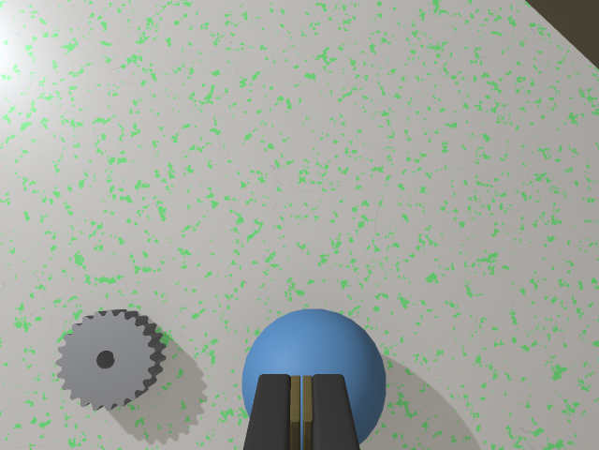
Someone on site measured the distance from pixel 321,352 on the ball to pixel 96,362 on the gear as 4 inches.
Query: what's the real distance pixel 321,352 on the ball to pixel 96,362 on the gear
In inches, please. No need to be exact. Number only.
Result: 4
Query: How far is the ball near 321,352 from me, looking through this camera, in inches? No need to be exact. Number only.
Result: 7
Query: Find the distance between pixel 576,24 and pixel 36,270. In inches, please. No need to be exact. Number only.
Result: 59
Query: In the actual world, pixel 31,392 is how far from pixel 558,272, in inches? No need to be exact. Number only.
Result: 10
